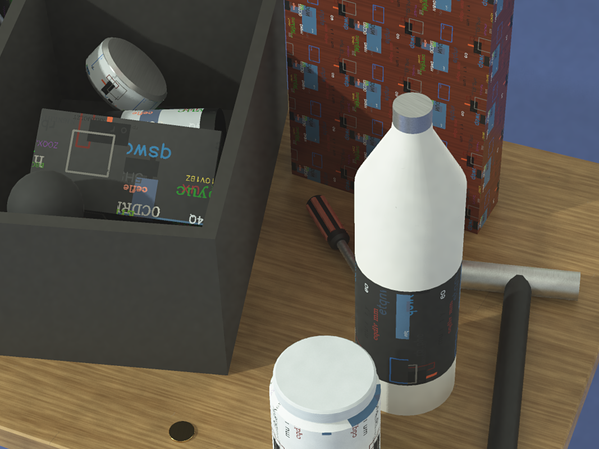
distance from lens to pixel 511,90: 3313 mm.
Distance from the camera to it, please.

3313 mm

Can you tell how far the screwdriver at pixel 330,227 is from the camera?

Approx. 1631 mm

